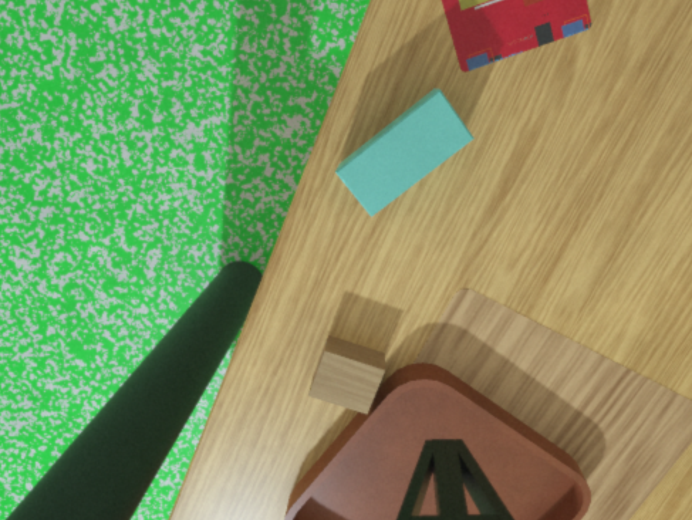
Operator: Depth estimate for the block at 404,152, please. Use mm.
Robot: 333 mm.
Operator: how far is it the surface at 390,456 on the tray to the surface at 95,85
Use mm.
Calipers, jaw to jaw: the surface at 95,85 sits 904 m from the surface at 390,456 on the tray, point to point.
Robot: 904 m can't be right. It looks like about 904 mm.
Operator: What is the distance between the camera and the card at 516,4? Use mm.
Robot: 339 mm.
